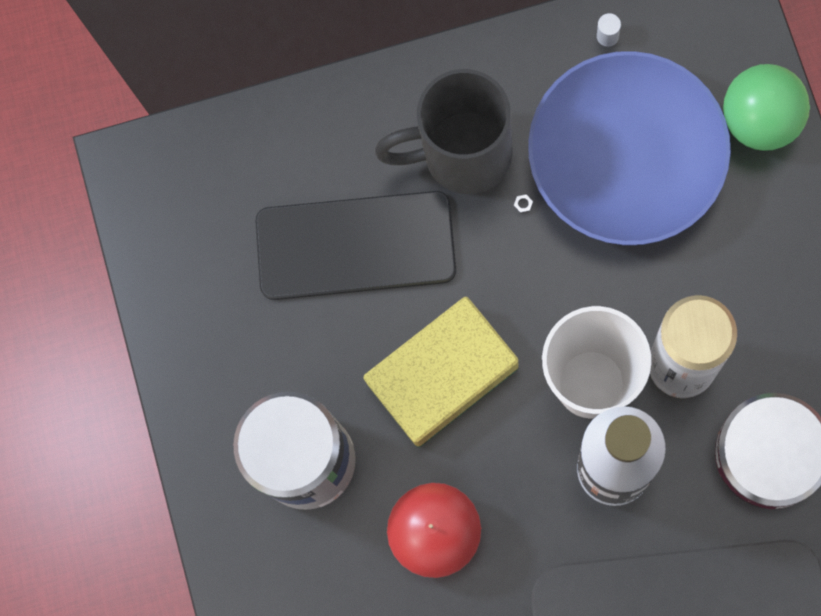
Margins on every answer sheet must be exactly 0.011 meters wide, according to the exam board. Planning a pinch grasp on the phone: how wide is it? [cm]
7.5

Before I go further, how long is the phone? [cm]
15.3

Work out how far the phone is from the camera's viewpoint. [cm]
123.6

